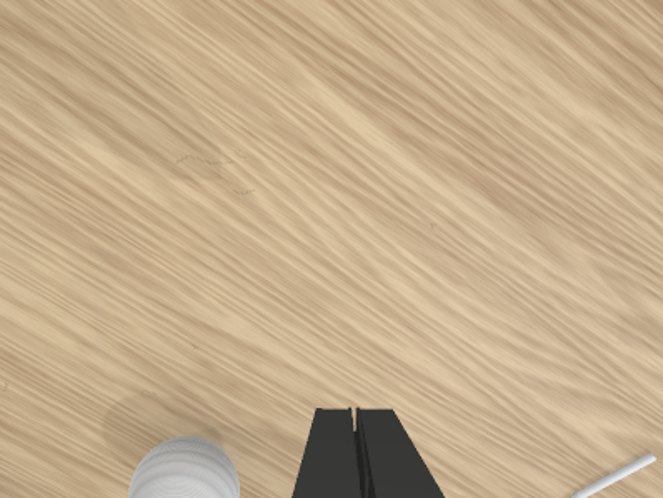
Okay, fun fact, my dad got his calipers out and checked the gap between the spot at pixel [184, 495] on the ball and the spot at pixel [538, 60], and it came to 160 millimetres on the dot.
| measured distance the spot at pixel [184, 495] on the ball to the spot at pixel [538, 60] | 160 millimetres |
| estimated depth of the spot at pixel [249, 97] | 163 millimetres |
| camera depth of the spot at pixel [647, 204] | 179 millimetres |
